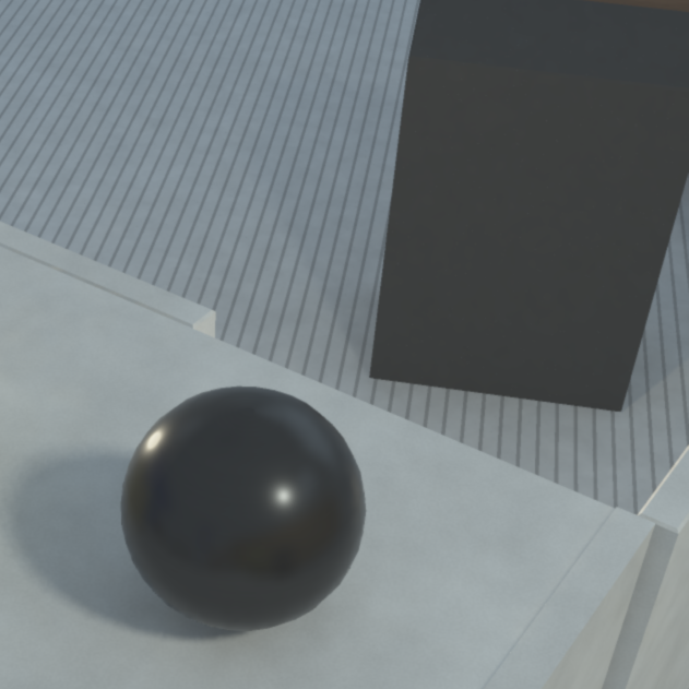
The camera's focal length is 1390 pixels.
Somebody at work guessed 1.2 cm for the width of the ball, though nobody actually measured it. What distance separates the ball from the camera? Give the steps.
Actual size ~ 6.4 cm
Opposite edges: (121, 508), (365, 508)
Size in pixels = 365 - 121 = 244 px
Depth = focal length * actual size / size in pixels = 1390 * 6.4 / 244 = 36.5 cm
